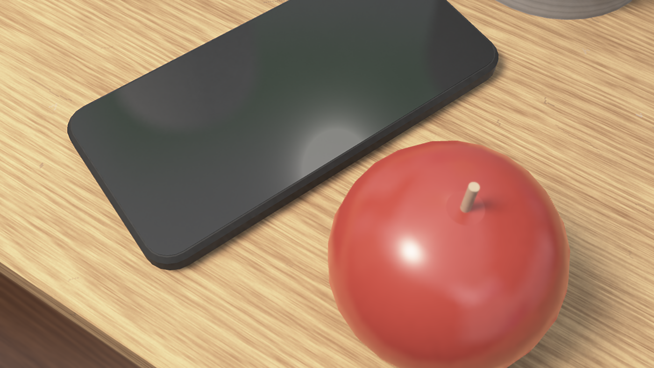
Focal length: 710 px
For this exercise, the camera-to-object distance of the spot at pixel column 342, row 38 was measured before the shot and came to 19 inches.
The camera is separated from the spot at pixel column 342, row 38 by 19 inches.
